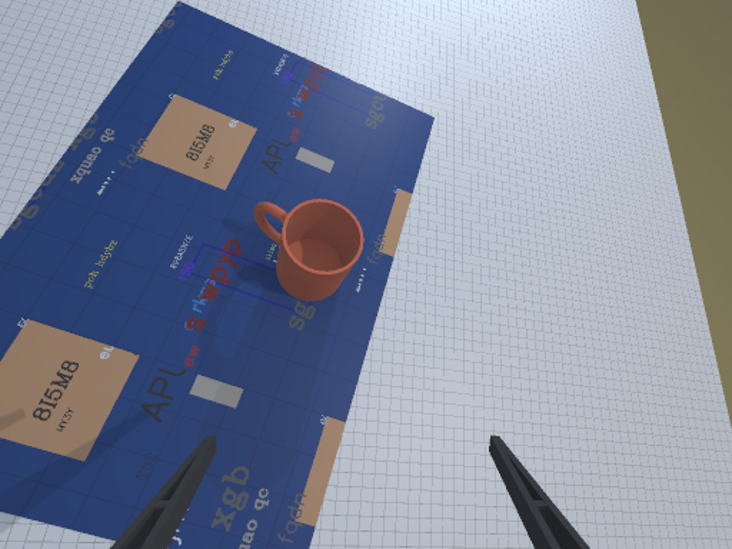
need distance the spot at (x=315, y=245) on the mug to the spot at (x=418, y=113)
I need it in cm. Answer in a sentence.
The distance from the spot at (x=315, y=245) on the mug to the spot at (x=418, y=113) is 25.2 cm.

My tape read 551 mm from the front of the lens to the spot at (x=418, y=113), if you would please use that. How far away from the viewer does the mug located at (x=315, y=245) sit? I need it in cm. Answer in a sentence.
The camera sees the mug located at (x=315, y=245) at a depth of 44.4 cm.

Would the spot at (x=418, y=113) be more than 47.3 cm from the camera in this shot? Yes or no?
yes

